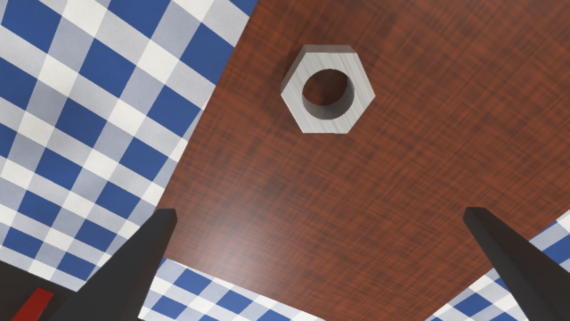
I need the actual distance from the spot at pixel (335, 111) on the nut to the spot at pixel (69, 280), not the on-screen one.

237 millimeters

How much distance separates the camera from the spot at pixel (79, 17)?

152 millimeters

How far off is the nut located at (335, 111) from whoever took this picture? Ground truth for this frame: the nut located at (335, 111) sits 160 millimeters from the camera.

160 millimeters

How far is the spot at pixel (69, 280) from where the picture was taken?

240 millimeters

